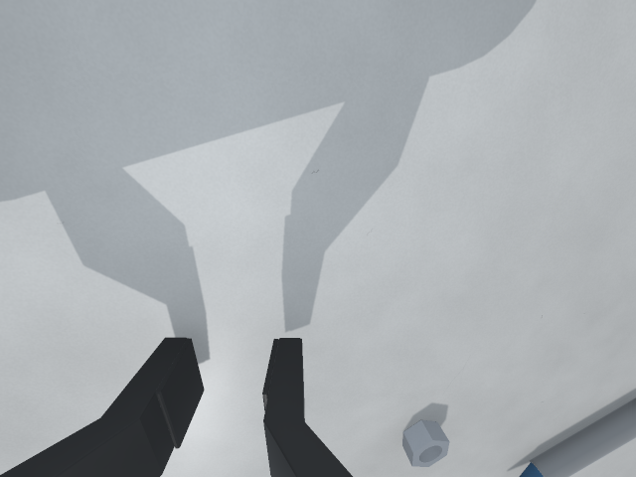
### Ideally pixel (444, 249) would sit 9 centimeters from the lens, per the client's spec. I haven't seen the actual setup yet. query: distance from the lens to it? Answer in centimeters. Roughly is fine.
10

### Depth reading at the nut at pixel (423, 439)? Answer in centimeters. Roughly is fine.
13

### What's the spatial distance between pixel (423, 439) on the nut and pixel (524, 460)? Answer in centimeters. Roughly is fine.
11

